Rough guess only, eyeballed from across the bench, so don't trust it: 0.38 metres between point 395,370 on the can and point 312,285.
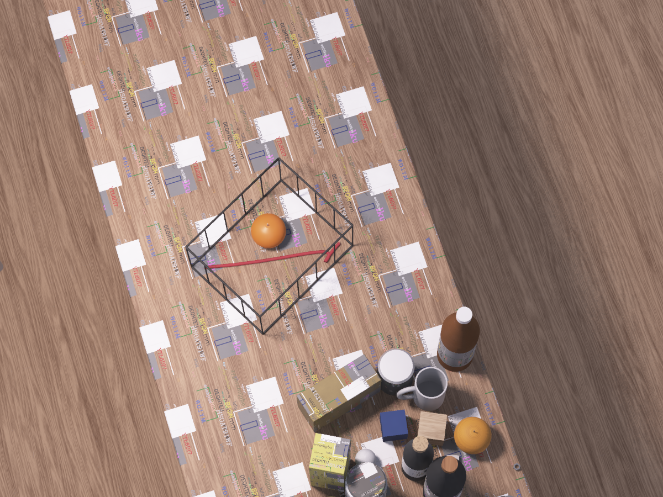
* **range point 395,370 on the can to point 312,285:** 0.29 metres.
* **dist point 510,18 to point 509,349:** 0.94 metres.
